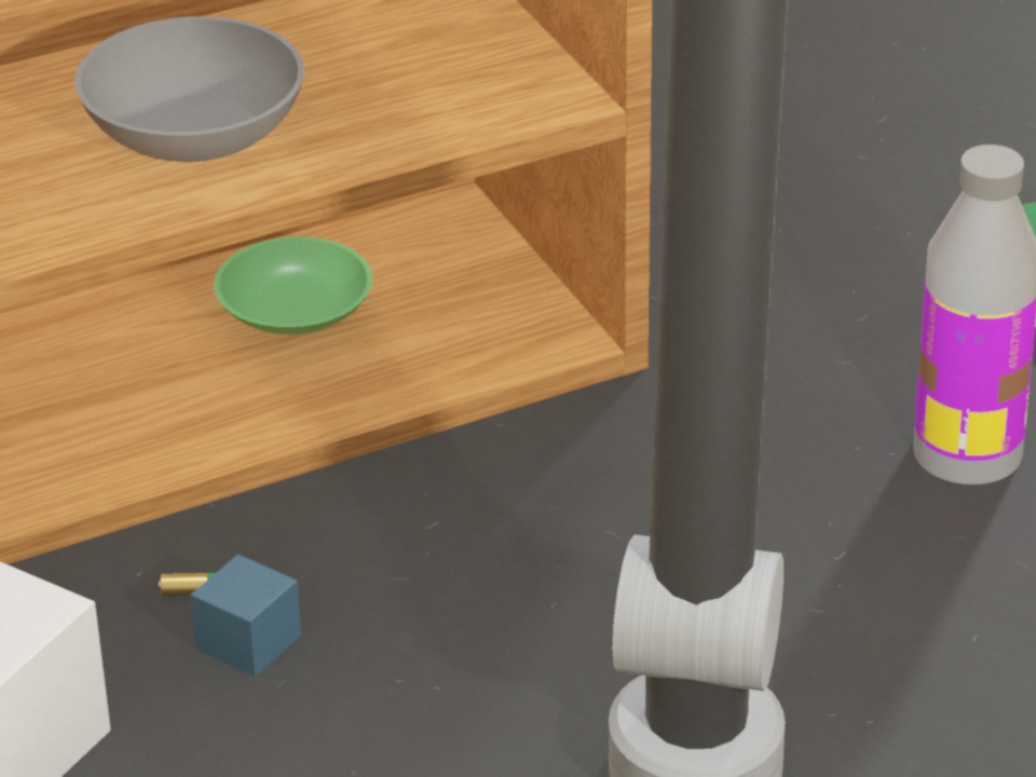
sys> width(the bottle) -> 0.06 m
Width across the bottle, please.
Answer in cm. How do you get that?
True size ≈ 6.0 cm (given)
Answer: 6.0 cm
